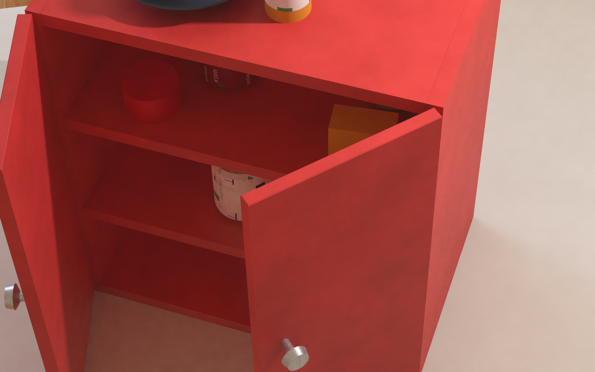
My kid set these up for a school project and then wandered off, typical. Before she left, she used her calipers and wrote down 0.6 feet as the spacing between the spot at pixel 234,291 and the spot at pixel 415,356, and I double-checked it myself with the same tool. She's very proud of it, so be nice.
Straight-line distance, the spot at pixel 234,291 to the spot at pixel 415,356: 0.6 feet.
